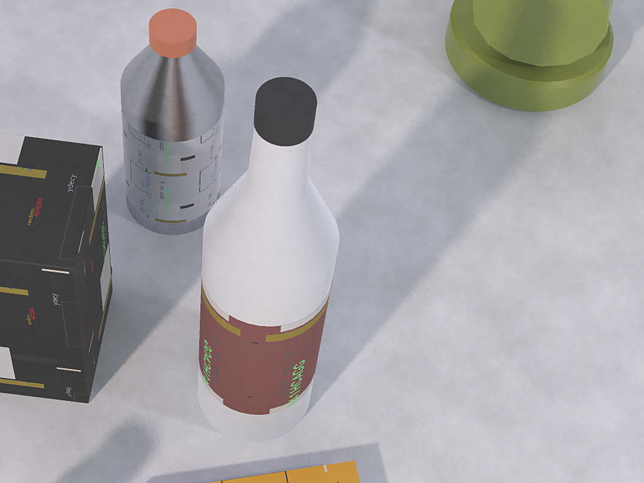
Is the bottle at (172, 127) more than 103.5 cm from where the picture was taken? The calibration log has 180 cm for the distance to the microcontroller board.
no
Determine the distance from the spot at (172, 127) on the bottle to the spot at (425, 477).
roughly 28.2 cm
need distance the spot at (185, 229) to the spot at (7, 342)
About 18.2 cm.
